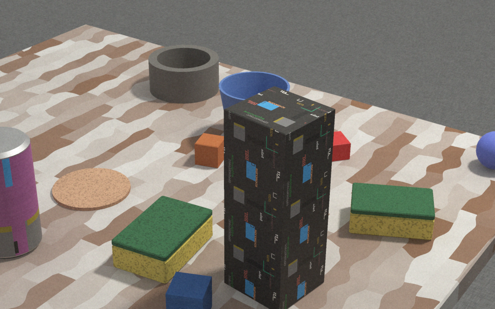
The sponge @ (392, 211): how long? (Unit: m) 0.087
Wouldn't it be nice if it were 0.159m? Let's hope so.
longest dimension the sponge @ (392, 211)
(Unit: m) 0.087
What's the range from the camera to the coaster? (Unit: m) 0.998
